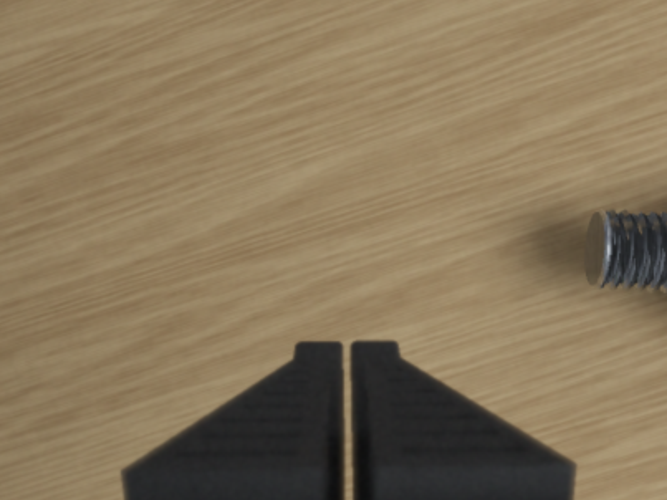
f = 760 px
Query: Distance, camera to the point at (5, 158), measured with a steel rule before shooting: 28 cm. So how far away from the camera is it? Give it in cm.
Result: 28
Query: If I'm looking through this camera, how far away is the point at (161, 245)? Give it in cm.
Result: 27.3
